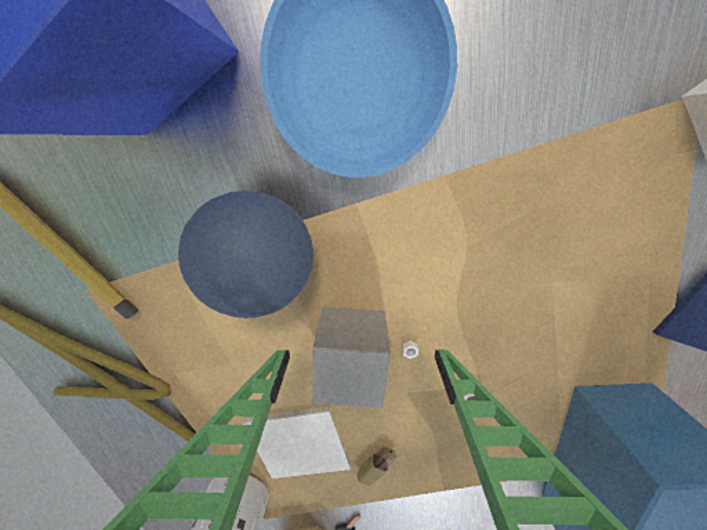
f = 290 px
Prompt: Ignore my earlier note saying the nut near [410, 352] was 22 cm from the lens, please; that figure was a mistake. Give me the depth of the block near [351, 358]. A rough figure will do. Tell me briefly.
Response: It's roughly 15 cm from the lens.

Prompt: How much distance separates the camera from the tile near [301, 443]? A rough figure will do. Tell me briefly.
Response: It's roughly 23 cm from the lens.

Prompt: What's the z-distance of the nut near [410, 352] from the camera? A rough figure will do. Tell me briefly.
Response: About 20 cm from the camera.

